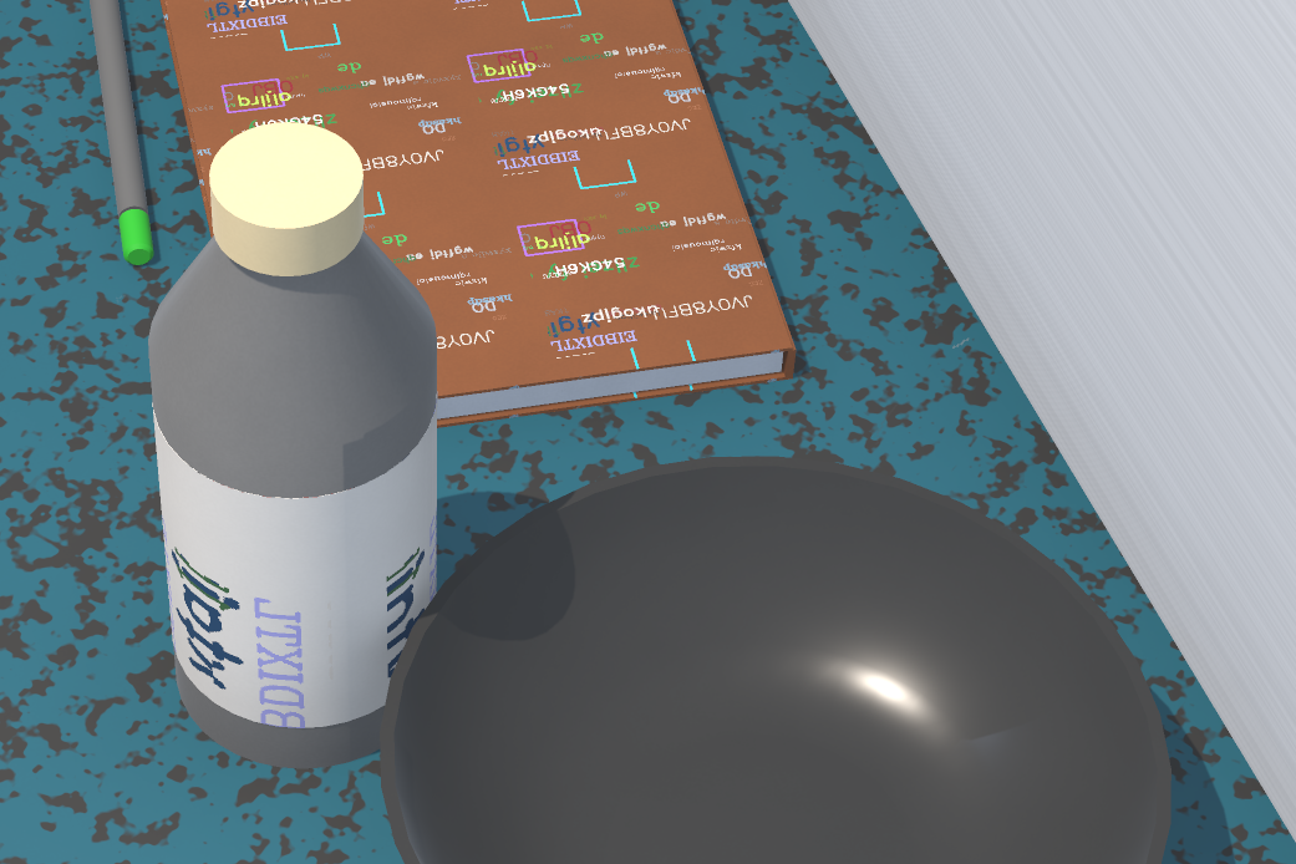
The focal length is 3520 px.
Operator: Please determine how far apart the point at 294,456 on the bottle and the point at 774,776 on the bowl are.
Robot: Approximately 0.145 m.
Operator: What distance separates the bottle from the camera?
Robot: Approximately 0.706 m.
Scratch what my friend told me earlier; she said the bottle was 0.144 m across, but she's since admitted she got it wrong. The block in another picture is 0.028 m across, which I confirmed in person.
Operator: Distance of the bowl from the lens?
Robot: Approximately 0.783 m.
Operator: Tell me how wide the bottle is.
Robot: Approximately 0.058 m.
